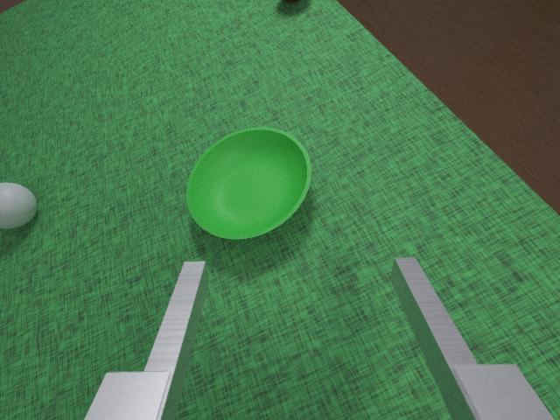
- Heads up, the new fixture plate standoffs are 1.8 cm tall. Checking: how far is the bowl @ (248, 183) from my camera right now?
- 26.3 cm
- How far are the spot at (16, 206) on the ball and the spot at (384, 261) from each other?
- 31.5 cm
